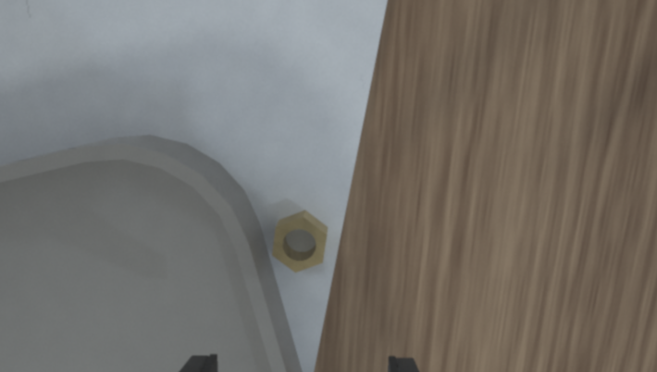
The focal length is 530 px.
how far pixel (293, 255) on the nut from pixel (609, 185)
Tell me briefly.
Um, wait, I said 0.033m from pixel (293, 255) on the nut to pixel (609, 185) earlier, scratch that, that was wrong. Around 0.104m.
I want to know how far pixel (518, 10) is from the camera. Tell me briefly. 0.158m, roughly.
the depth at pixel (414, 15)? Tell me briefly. Estimated at 0.159m.
